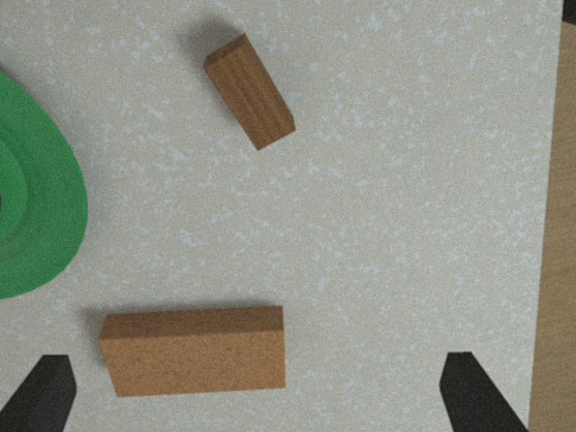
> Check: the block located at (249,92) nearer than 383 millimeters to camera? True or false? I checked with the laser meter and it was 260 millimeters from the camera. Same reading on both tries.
True.
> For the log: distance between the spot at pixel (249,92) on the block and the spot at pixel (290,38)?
Roughly 42 millimeters.
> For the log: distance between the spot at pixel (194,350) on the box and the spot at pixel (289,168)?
Roughly 164 millimeters.
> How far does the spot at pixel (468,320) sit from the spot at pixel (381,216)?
Roughly 141 millimeters.
